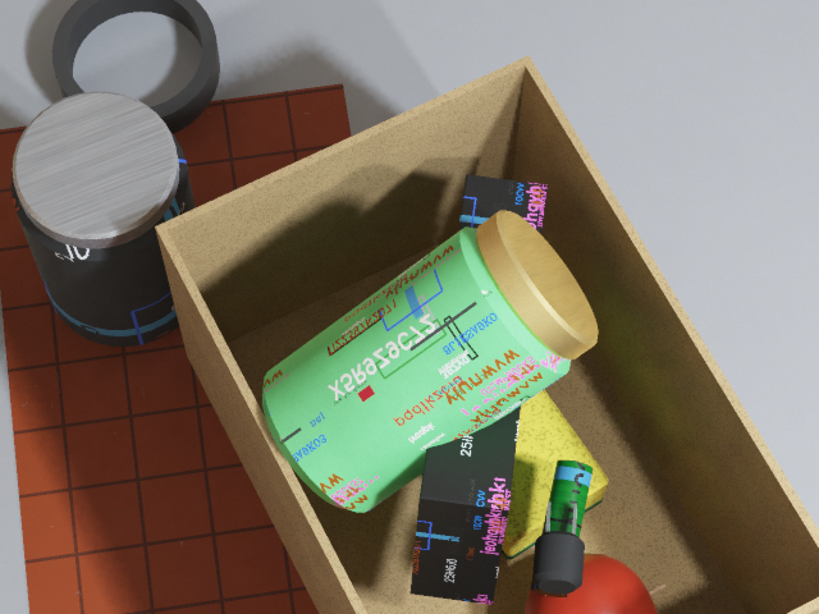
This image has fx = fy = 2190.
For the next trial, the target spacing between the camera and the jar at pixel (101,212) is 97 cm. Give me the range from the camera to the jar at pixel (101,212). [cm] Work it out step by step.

Actual size: about 8.4 cm
Endpoints: (30, 245), (190, 192)
Size in pixels = sqrt((190 - 30)^2 + (245 - 192)^2) = 169 px
Distance = focal length * actual size / size in pixels = 2190 * 8.4 / 169 = 108.9 cm
